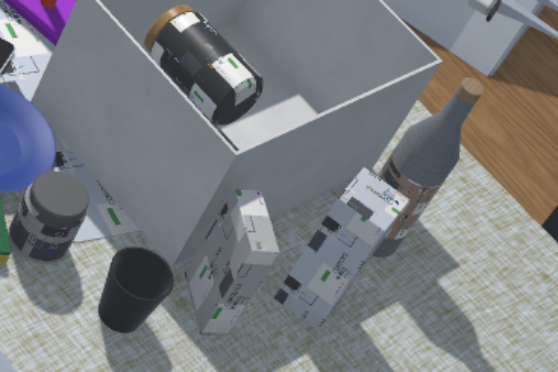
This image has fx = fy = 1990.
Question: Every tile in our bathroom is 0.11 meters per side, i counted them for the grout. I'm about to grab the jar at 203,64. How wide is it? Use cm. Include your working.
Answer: Depth ≈ 253.1 cm
Edge pixels: (179, 86), (226, 42)
Apparent size = √((226 − 179)² + (86 − 42)²) = 64 px
Actual size = depth × apparent size ÷ focal length = 253.1 × 64 ÷ 1990 = 8.1 cm
